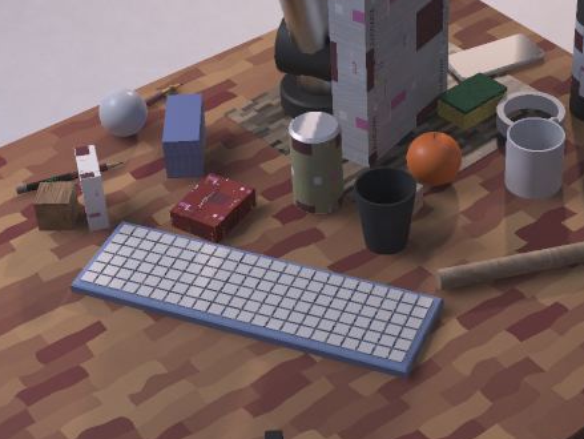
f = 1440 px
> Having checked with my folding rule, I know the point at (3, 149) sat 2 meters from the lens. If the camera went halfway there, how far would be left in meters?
That comes to 1 meter.
